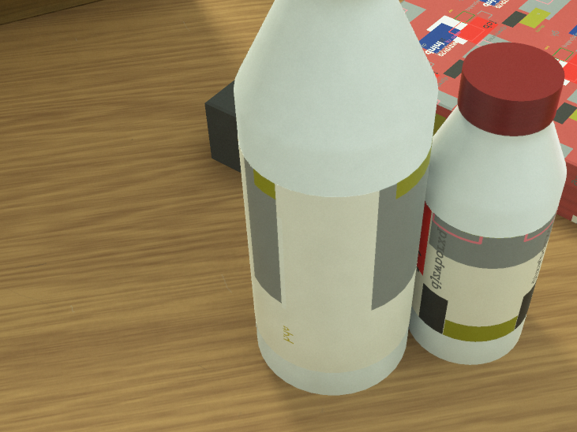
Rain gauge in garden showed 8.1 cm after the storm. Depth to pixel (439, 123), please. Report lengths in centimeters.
Relative to the camera, pixel (439, 123) sits at a depth of 38.3 cm.
